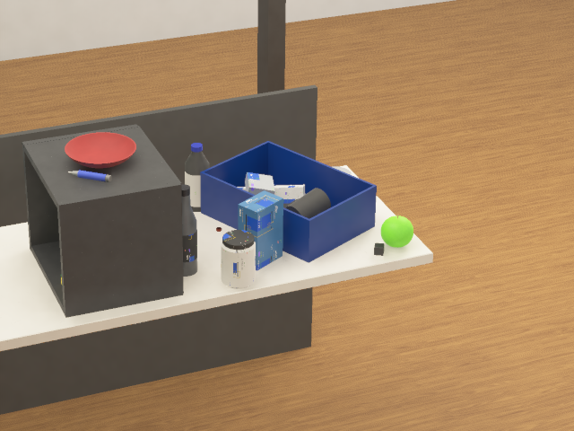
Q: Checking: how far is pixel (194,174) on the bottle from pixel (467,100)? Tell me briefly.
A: roughly 2.73 m
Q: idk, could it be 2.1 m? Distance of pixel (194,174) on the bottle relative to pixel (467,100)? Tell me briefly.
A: roughly 2.73 m
